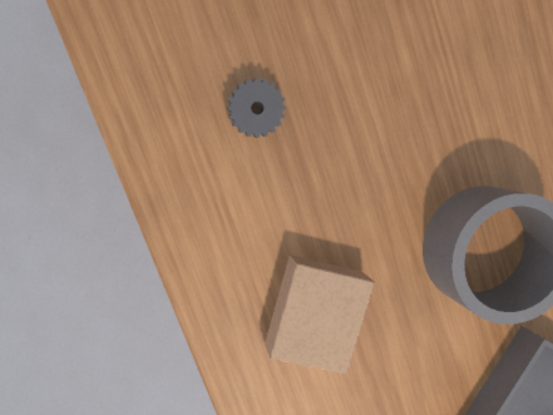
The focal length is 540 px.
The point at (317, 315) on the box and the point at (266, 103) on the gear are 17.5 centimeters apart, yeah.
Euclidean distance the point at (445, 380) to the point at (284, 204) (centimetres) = 22.8
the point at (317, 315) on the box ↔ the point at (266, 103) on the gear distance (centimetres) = 17.5
